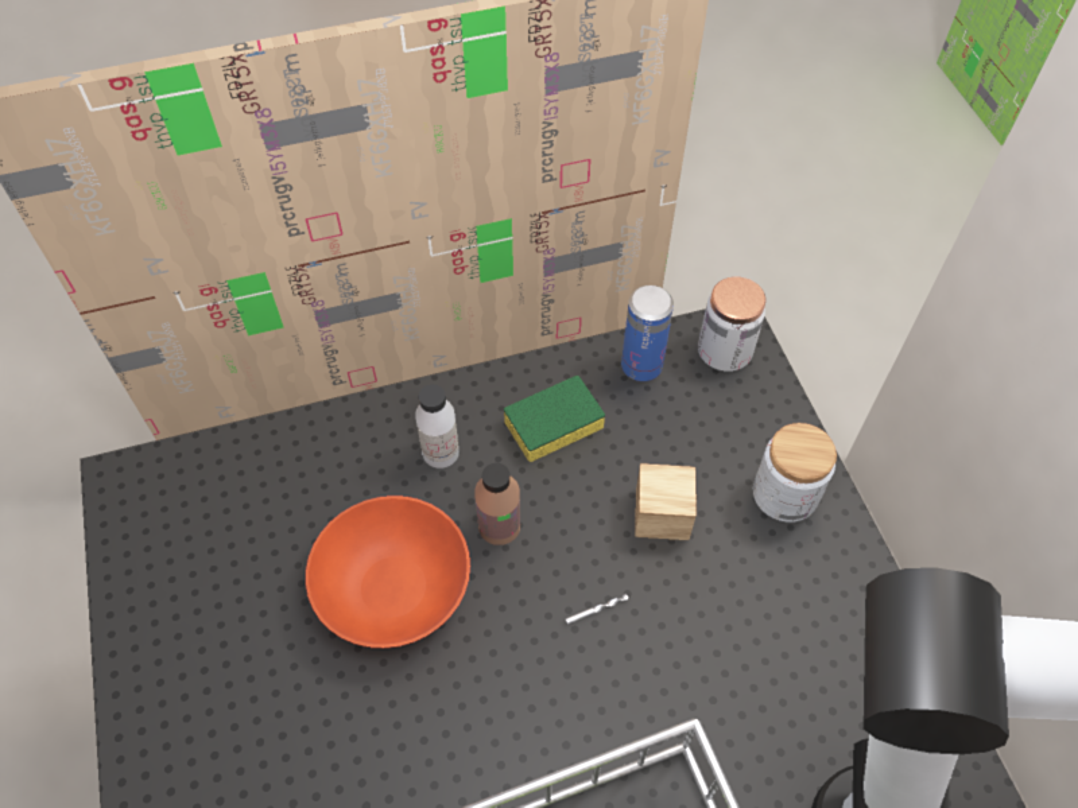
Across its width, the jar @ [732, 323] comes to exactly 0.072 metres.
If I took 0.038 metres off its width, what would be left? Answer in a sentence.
That would be 0.034 metres.
